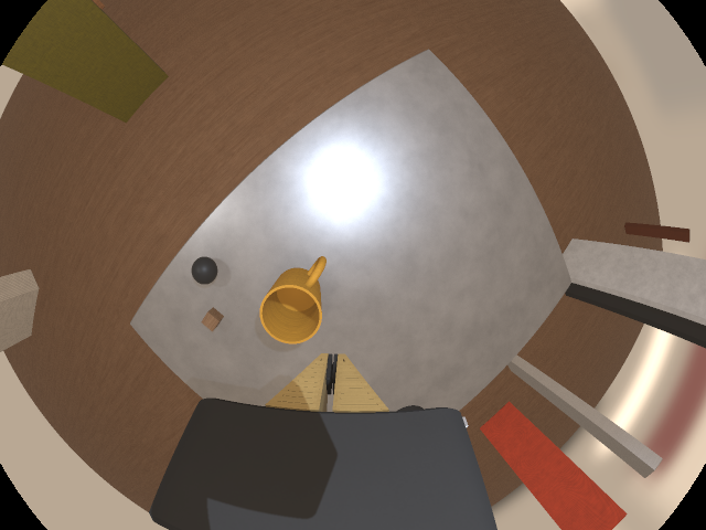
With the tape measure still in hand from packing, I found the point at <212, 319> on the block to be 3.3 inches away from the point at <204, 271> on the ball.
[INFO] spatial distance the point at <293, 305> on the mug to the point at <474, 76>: 69.5 inches
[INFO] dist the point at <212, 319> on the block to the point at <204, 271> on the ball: 3.3 inches
